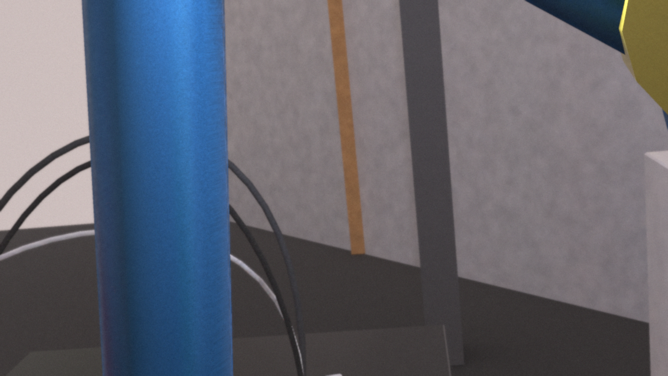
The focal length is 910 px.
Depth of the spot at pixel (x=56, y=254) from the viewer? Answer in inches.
184.9
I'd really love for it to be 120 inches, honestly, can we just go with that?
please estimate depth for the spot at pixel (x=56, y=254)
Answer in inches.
184.9
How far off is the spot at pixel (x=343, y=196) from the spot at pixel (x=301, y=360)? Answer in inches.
128.1
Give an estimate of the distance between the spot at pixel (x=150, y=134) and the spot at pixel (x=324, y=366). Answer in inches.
25.1
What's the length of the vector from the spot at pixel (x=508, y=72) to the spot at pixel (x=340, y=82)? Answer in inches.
37.1
